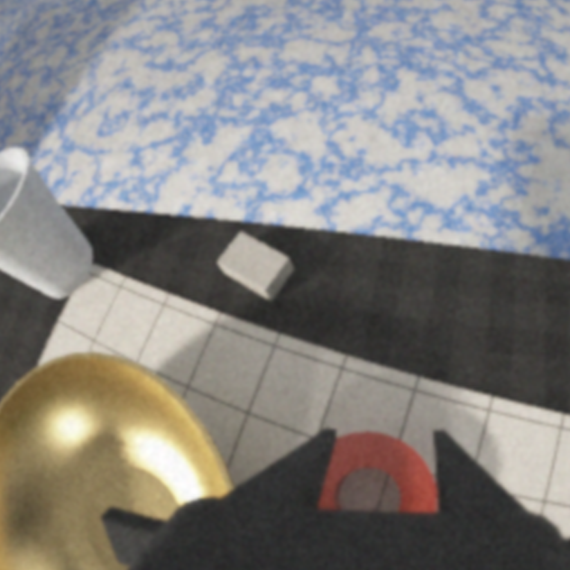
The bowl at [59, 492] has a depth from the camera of 24 cm.
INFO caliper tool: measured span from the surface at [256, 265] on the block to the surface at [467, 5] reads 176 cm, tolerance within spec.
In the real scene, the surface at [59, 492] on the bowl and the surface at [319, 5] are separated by 188 cm, point to point.
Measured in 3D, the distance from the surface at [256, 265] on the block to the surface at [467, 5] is 176 cm.
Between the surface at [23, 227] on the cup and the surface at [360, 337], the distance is 22 cm.
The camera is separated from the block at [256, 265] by 27 cm.
